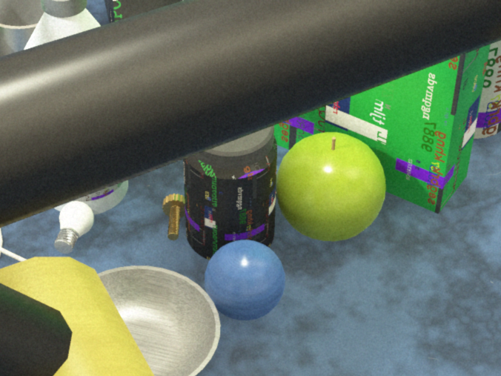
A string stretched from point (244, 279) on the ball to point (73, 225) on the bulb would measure 5.8 inches.
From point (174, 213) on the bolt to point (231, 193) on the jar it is 3.4 inches.
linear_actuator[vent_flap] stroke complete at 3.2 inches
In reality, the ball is 2.1 inches wide.
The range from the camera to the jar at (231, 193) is 34.6 inches.
